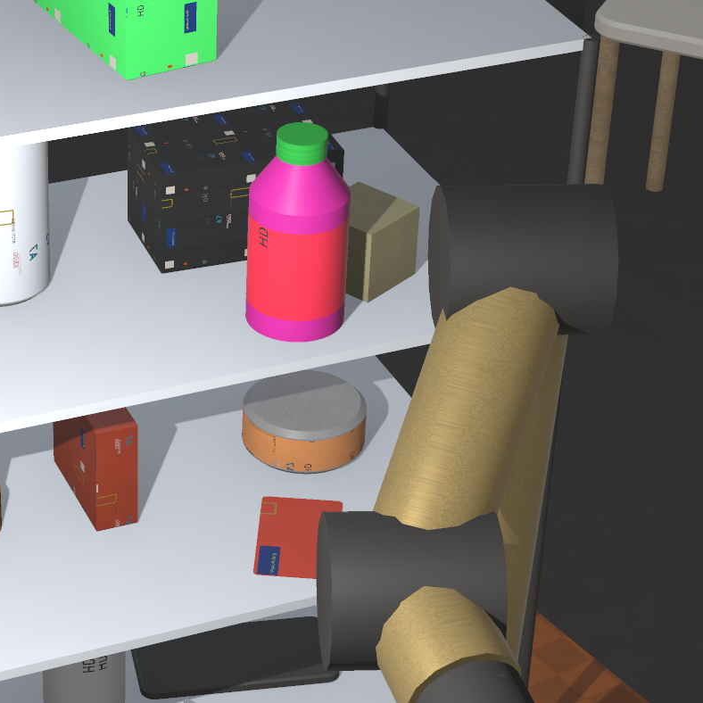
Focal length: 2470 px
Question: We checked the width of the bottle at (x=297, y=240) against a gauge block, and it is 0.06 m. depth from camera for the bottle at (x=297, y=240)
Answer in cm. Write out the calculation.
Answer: Physical span ~ 6.0 cm (given)
Edges: (248, 230), (348, 234)
Apparent span = sqrt((348 - 248)**2 + (234 - 230)**2) = 100 px
Distance = focal length * physical span / apparent span = 2470 * 6.0 / 100 = 148.2 cm
